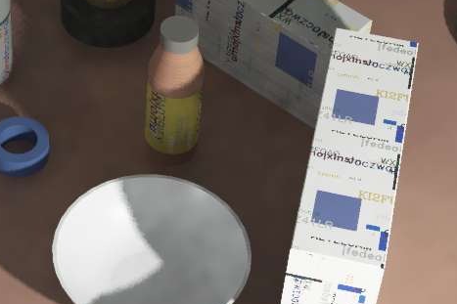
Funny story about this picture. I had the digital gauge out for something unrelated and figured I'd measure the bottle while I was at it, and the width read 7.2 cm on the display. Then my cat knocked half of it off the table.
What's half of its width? 3.6 cm.
